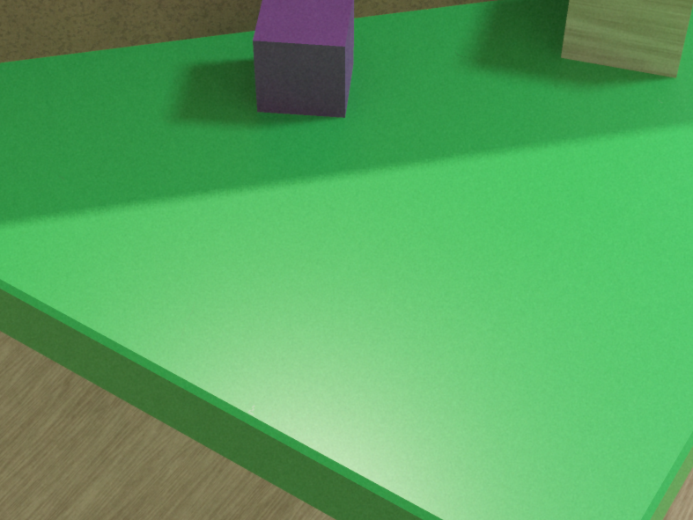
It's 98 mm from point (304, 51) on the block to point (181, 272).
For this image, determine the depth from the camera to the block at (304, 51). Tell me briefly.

The block at (304, 51) sits 497 mm from the camera.

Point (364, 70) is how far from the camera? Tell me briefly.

In camera coordinates, point (364, 70) has a depth of 538 mm.

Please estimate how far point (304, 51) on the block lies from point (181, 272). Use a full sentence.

From point (304, 51) on the block to point (181, 272) it is 98 mm.

